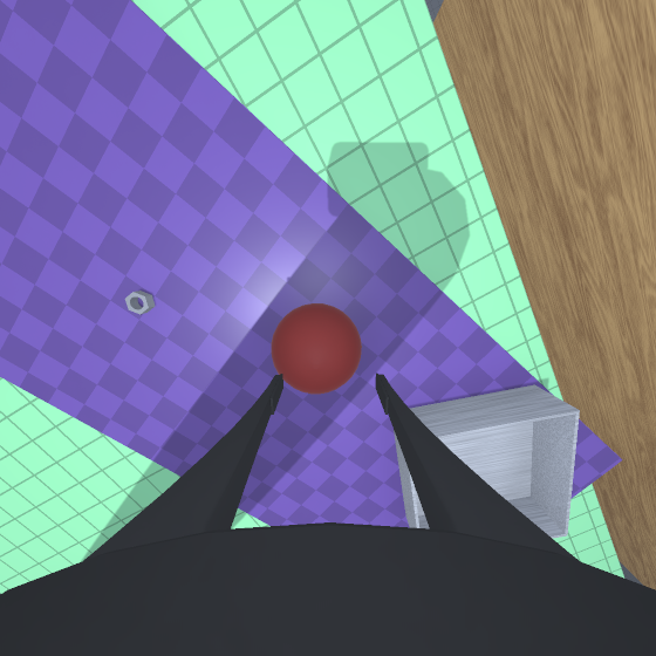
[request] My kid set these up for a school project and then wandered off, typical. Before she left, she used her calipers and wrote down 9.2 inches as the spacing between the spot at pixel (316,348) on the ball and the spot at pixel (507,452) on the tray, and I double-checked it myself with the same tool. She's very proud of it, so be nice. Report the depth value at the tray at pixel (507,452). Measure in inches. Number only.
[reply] 9.2
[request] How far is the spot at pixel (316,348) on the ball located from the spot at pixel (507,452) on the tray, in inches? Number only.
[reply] 9.2
